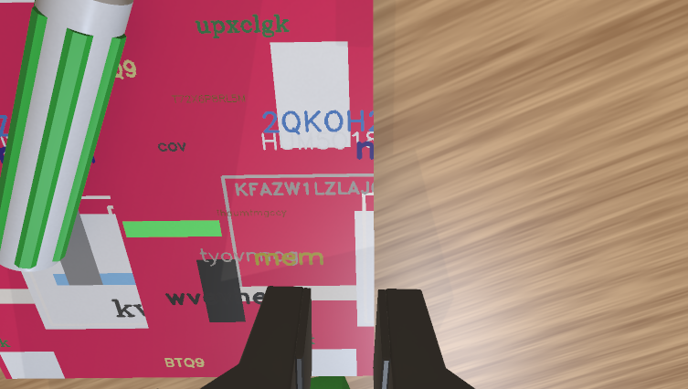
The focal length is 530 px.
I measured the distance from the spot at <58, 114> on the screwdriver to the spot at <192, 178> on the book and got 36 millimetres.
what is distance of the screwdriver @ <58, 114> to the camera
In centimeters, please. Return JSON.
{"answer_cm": 11.2}
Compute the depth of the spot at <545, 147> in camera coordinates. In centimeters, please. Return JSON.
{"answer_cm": 14.5}
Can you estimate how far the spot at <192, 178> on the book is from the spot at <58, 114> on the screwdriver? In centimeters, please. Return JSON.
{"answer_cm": 3.6}
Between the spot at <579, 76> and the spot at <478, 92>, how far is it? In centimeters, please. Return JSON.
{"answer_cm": 2.6}
